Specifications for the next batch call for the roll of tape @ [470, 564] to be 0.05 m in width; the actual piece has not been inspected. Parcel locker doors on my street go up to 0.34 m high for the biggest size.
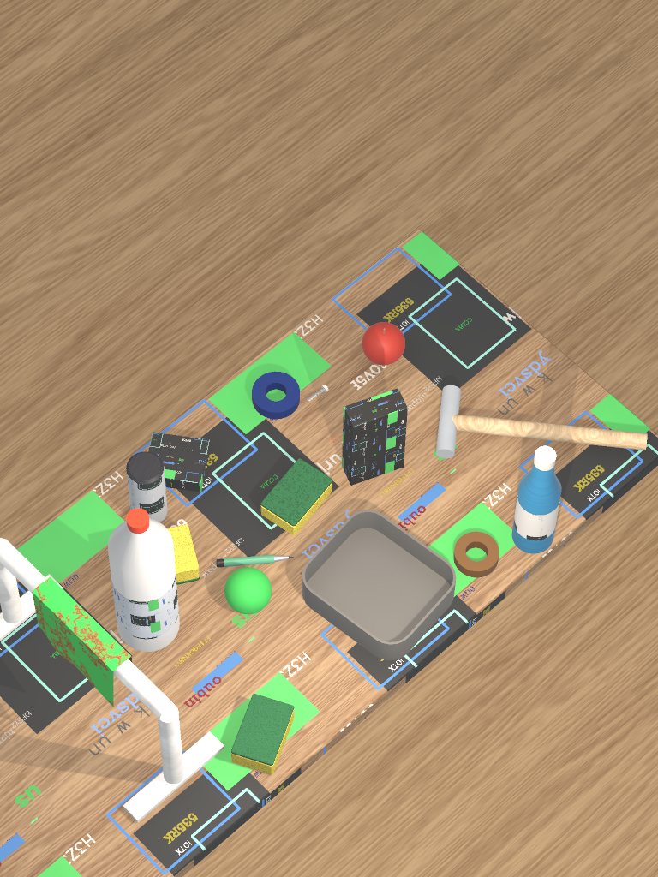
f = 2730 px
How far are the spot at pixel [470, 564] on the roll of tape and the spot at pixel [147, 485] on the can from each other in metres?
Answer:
0.47 m
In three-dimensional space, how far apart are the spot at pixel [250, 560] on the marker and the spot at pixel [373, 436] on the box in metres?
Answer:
My estimate is 0.25 m.
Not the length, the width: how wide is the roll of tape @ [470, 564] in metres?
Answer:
About 0.06 m across.
